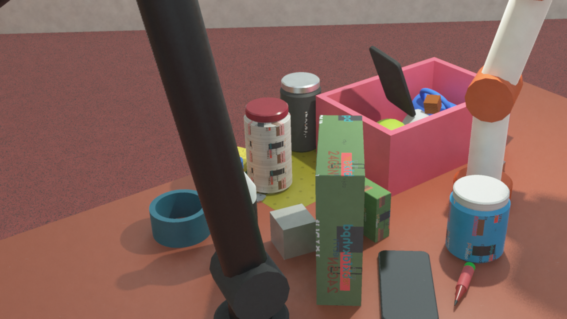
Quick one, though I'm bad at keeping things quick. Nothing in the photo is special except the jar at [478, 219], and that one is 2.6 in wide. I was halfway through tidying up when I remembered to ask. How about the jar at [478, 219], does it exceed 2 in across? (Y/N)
Y.
